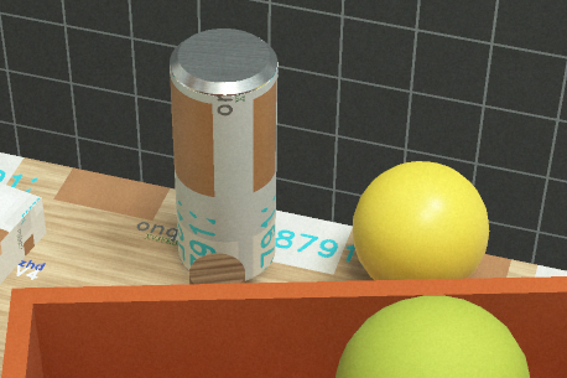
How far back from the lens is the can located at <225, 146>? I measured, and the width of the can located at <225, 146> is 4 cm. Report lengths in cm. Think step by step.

Physical span ≈ 4.0 cm (your figure)
Opposite edges: (173, 154), (275, 154)
Apparent span = 275 - 173 = 102 px
Focal length ≈ 1520 px
Depth = focal length * physical span / apparent span = 1520 * 4.0 / 102 = 59.6 cm
